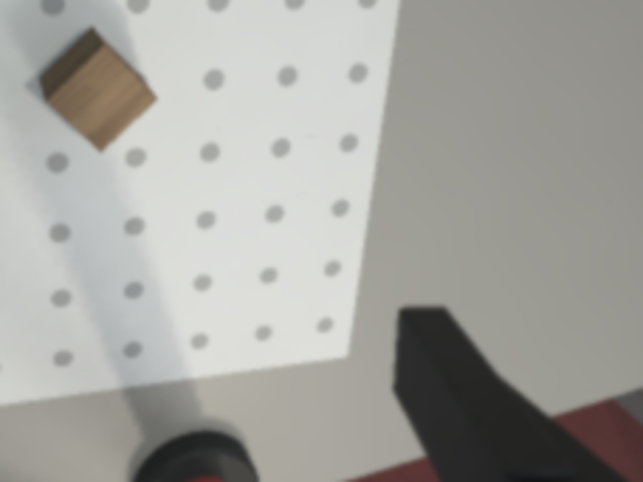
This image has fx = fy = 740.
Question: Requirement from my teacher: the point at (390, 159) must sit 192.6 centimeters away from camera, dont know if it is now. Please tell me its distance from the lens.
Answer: The depth is 49.2 centimeters.

